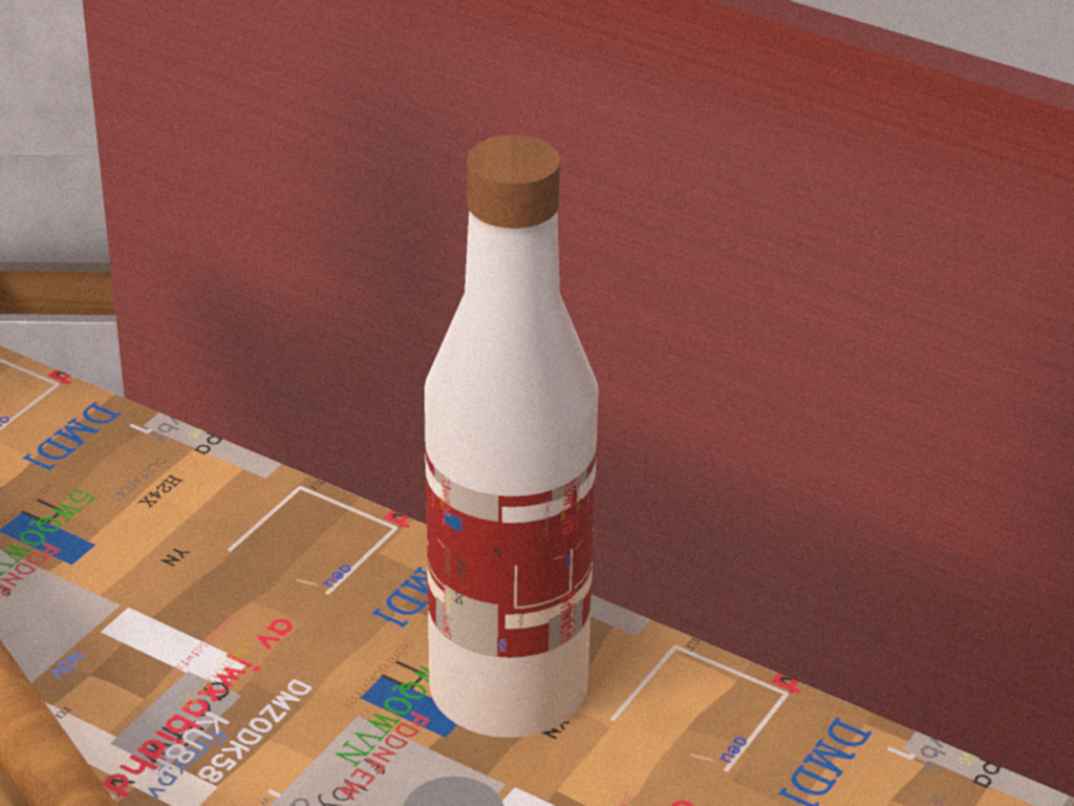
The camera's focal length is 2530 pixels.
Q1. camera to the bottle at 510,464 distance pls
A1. 856 millimeters.

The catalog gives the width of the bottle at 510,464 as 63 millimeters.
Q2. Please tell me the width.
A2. 63 millimeters.

